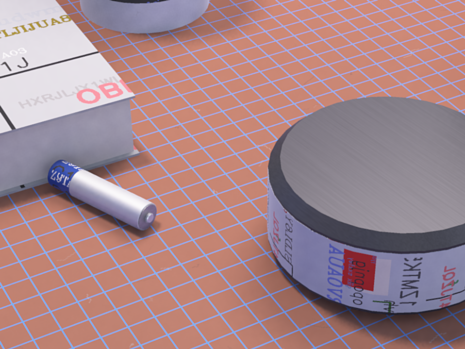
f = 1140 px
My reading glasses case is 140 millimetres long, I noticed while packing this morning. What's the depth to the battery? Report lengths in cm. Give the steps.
True size: about 1.0 cm
Edge pixels: (95, 207), (108, 181)
Apparent size = sqrt((108 - 95)^2 + (207 - 181)^2) = 29 px
Distance = focal length * true size / apparent size = 1140 * 1.0 / 29 = 39.3 cm
